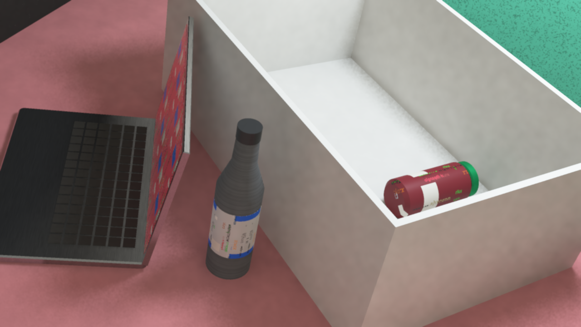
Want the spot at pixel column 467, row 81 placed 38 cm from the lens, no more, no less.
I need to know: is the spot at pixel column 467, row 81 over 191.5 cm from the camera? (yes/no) No.
